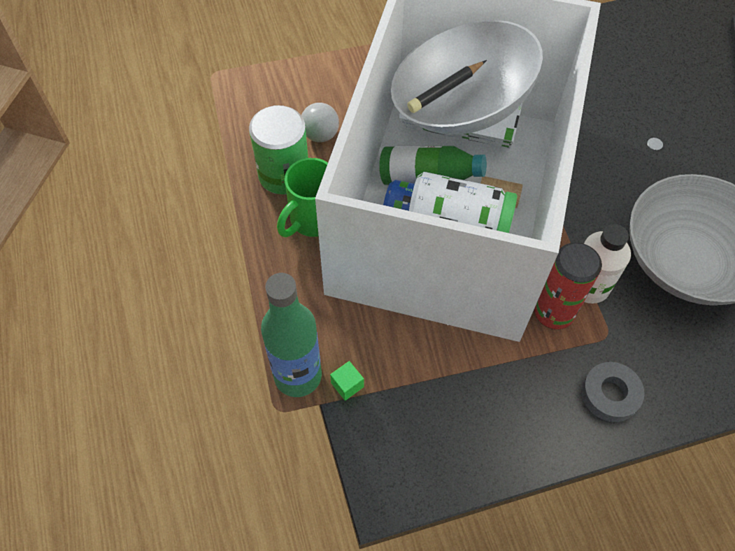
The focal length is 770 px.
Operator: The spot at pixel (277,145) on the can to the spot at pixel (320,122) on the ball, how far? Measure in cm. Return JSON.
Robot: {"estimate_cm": 11.9}
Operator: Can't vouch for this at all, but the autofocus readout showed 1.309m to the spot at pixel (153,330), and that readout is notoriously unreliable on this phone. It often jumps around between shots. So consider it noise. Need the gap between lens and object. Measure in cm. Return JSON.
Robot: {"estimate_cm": 188.4}
